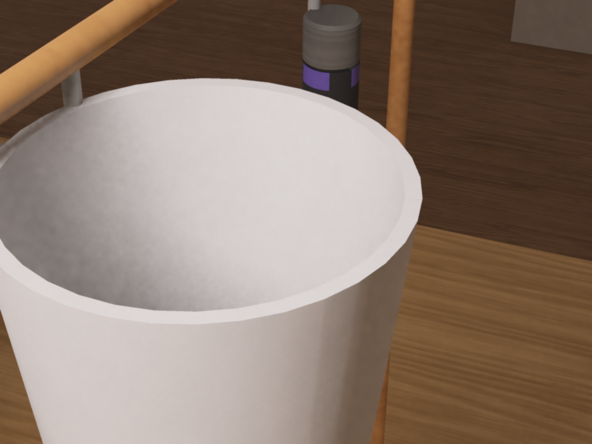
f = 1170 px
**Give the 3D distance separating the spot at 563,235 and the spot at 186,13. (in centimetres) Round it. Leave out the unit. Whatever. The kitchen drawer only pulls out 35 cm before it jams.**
127

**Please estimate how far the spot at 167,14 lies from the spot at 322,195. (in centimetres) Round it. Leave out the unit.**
286

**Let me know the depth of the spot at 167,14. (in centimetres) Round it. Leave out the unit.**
302

